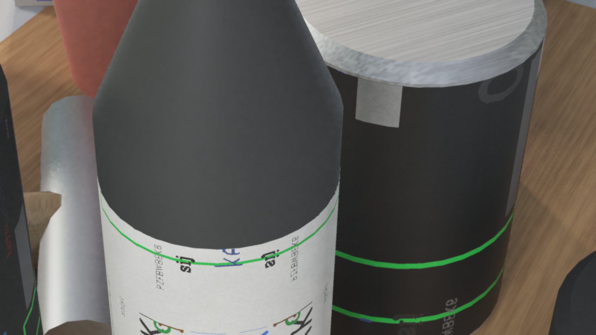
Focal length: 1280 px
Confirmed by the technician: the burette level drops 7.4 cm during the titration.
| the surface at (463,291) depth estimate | 37.9 cm |
